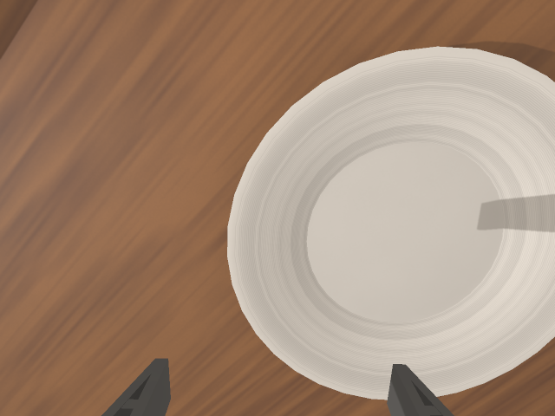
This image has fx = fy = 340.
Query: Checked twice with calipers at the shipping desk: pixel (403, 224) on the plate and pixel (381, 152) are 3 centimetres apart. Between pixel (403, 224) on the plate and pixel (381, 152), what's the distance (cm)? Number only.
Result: 3
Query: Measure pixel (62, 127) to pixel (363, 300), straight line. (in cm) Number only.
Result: 14
